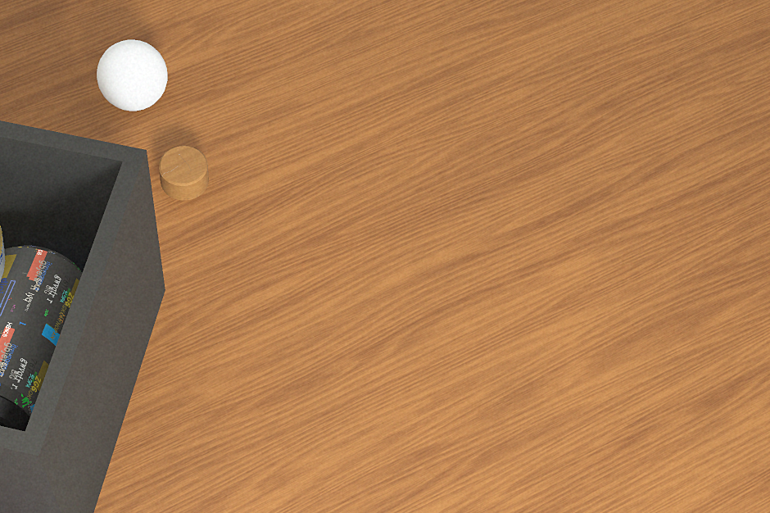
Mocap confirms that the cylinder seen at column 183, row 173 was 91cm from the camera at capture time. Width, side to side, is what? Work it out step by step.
Distance = 91.0 cm (given)
Edge pixels: (160, 173), (207, 173)
Apparent size = 207 - 160 = 47 px
Focal length ≈ 1300 px
Physical size = distance × apparent size / focal length = 91.0 × 47 / 1300 = 3.3 cm
